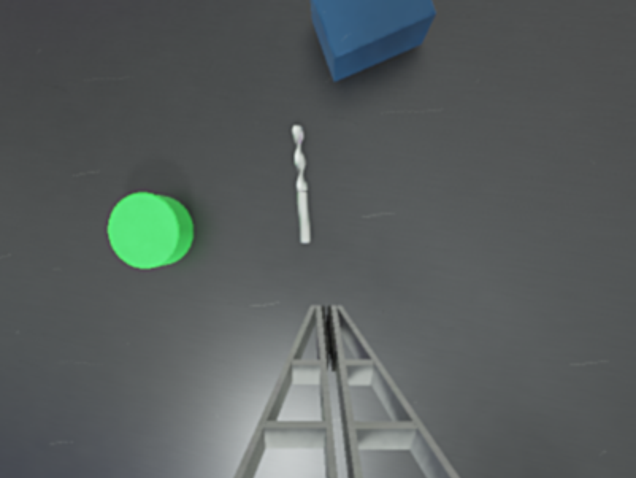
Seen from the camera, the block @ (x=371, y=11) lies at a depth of 17.9 cm.
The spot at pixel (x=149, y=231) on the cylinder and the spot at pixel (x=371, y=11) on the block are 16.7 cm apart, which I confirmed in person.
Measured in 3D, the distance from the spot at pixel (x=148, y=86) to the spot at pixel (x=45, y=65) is 7.4 cm.
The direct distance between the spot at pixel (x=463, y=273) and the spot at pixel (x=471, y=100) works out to 10 cm.
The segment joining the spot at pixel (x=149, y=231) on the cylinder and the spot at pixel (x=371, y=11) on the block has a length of 16.7 cm.
